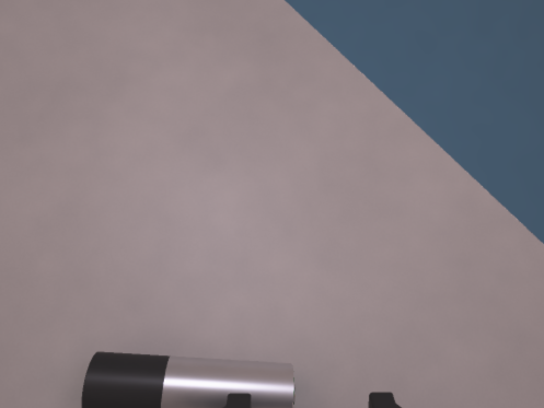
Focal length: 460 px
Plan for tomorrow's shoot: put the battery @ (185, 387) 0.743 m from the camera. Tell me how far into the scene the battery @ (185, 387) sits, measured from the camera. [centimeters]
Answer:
15.6 cm.
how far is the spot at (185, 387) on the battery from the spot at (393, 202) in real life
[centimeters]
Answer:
12 cm.
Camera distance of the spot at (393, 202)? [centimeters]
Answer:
21.3 cm.
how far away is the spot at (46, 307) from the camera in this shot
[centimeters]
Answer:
18.1 cm.
